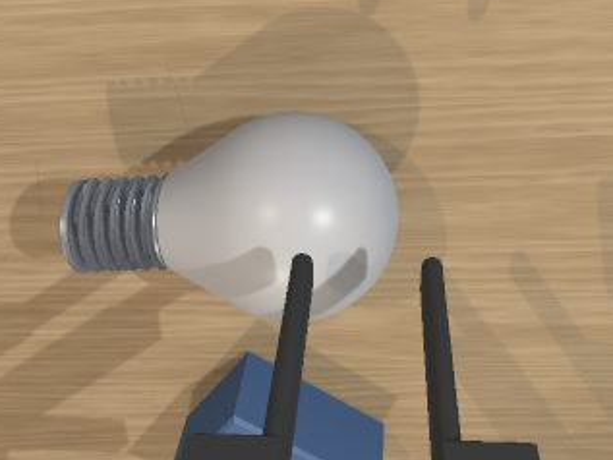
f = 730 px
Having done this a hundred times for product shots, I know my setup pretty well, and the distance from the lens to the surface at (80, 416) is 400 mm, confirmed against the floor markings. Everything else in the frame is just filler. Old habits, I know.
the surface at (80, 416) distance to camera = 400 mm
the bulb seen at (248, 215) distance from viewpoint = 229 mm
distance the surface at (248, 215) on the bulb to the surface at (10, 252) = 156 mm
